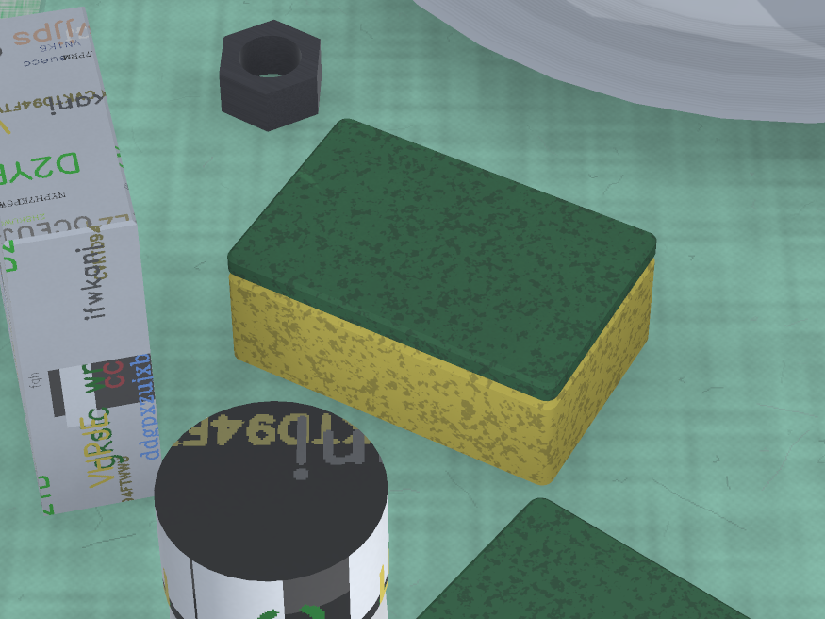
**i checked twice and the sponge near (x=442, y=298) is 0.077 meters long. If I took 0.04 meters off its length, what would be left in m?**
0.037

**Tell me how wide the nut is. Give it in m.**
0.021

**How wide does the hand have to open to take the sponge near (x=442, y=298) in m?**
0.053

